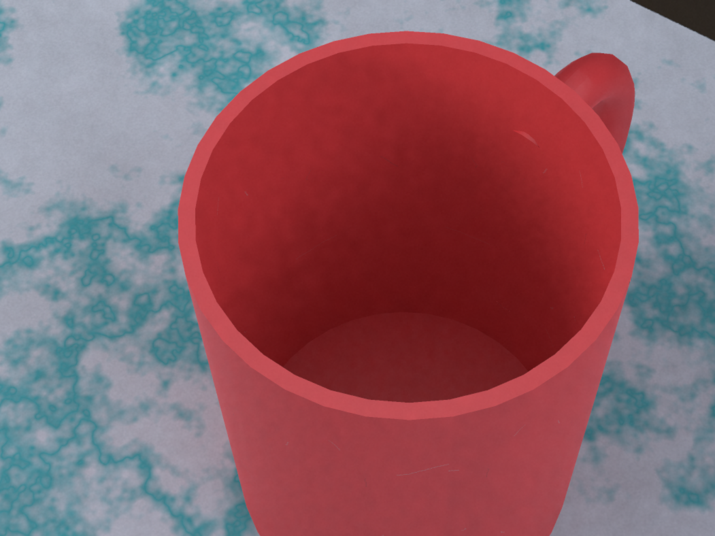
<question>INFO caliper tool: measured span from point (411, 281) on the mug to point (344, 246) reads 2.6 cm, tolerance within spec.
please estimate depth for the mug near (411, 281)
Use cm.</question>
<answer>33.2</answer>
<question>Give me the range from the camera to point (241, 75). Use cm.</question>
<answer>39.1</answer>
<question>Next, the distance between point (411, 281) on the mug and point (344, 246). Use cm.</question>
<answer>2.6</answer>
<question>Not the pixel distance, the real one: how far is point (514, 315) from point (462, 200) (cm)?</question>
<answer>4</answer>
